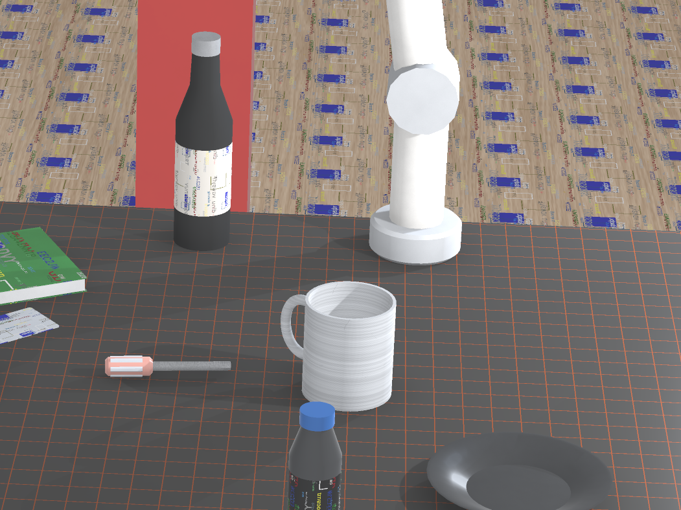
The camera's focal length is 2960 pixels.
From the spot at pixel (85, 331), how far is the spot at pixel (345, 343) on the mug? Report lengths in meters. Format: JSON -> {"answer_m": 0.31}
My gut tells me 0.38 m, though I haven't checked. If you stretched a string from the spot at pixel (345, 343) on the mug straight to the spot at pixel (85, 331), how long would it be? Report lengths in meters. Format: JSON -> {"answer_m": 0.31}
